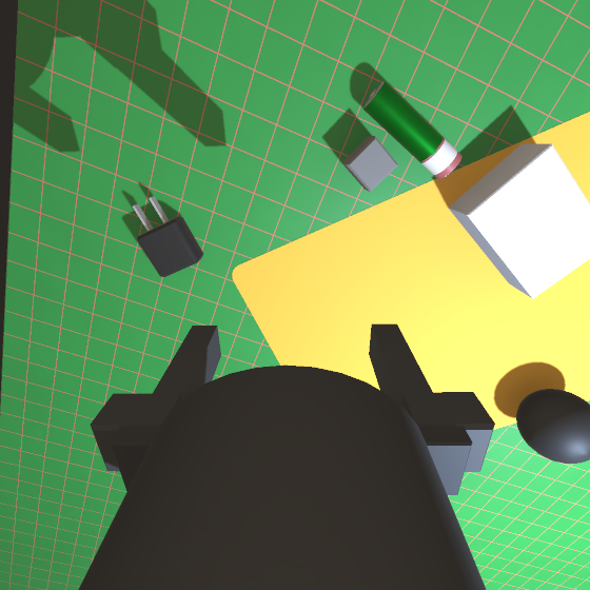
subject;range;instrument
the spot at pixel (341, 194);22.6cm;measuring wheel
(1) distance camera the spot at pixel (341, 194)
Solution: 22.6cm
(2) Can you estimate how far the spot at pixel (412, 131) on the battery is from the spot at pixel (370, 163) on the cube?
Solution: 3cm
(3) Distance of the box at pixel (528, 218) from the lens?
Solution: 20.4cm
